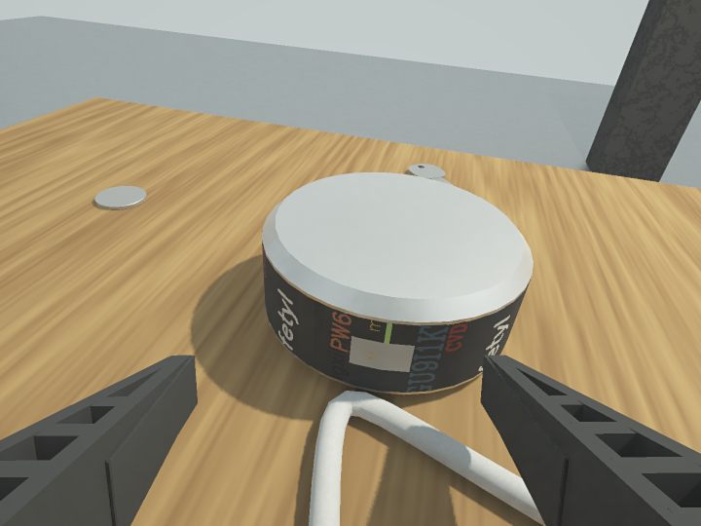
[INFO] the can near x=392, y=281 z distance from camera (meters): 0.113
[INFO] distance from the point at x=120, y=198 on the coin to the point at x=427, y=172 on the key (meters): 0.163
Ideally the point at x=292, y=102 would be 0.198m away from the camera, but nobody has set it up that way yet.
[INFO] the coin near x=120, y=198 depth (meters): 0.206
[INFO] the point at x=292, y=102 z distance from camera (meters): 2.694
